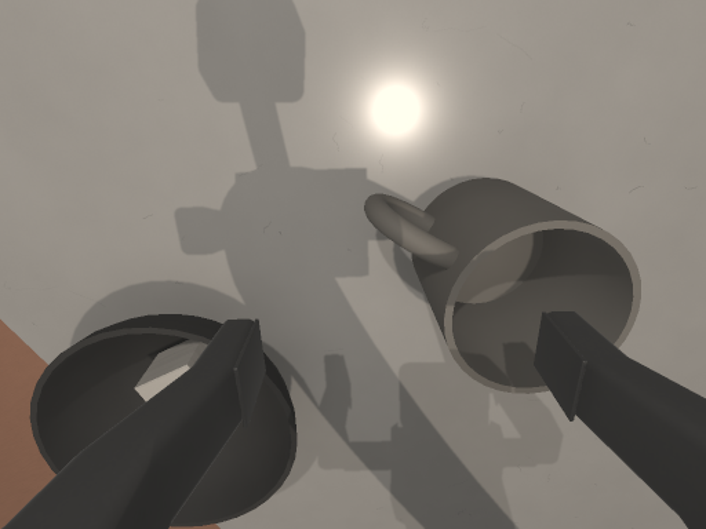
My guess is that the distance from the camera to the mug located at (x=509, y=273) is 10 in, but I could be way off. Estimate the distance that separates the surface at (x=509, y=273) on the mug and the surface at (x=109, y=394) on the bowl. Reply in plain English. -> As the crow flies, the surface at (x=509, y=273) on the mug to the surface at (x=109, y=394) on the bowl is 9.4 in.
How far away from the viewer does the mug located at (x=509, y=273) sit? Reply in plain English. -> Measured from the camera, the mug located at (x=509, y=273) is 9 in away.
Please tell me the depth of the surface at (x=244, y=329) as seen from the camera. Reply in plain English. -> The surface at (x=244, y=329) is at a depth of 4.3 in.
